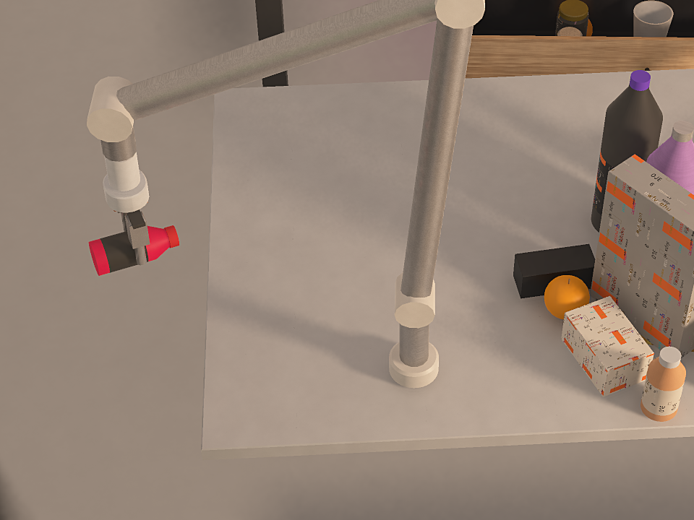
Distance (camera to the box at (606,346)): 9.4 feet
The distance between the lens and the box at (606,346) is 9.4 feet.
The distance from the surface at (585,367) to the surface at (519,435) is 0.7 feet.
